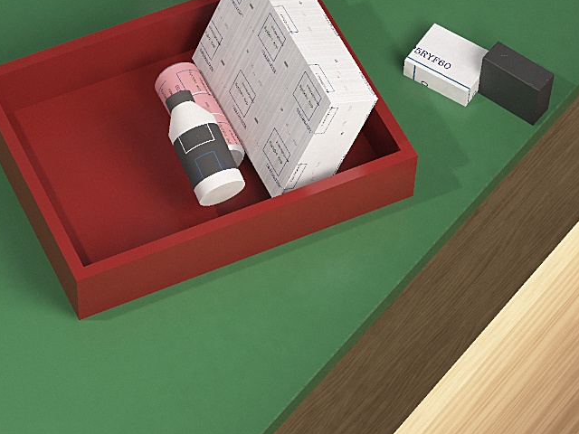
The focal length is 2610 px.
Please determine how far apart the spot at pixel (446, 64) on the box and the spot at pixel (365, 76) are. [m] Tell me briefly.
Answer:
The distance is about 0.12 m.
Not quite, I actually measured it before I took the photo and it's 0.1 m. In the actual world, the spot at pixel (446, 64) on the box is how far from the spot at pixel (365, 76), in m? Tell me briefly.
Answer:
It's 0.1 m.
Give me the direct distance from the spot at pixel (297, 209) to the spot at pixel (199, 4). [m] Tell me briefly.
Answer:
It comes to 0.24 m.
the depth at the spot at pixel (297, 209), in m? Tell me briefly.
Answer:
2.32 m from the camera.
